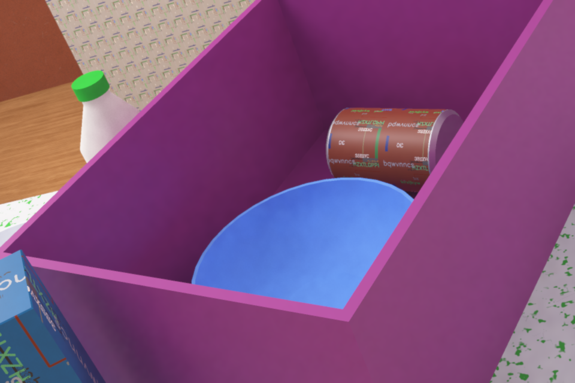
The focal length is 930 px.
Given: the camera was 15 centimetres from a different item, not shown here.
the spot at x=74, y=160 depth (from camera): 308 centimetres
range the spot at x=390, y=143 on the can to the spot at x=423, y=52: 11 centimetres
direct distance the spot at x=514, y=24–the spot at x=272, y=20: 24 centimetres
